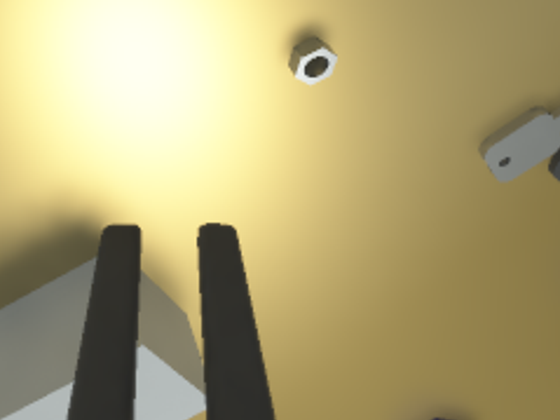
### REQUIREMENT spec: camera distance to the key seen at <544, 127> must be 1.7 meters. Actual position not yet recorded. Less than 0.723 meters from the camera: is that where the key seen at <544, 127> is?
Yes

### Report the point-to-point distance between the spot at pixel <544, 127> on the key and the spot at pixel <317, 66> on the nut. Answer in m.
0.087 meters

